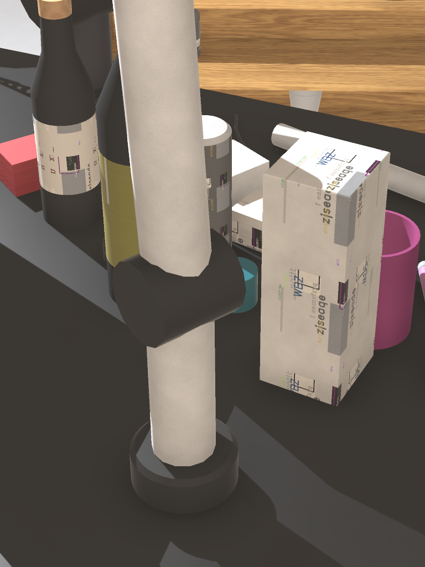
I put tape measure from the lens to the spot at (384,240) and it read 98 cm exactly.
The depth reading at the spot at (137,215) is 72 cm.
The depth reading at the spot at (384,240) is 98 cm.
